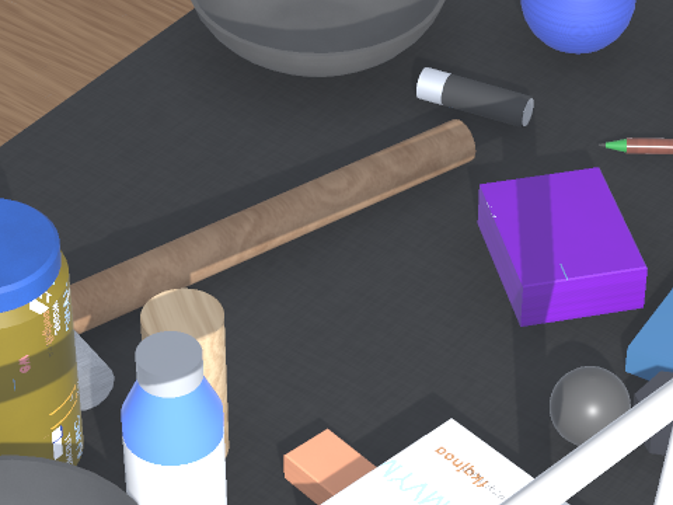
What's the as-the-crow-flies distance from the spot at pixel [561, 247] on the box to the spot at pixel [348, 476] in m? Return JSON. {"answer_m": 0.19}
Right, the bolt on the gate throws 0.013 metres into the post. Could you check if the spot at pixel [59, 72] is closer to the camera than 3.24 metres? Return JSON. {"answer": true}
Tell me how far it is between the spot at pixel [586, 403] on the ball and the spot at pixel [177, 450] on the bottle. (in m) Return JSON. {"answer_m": 0.21}
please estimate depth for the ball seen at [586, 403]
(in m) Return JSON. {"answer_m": 1.31}
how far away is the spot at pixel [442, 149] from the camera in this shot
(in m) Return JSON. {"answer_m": 1.48}
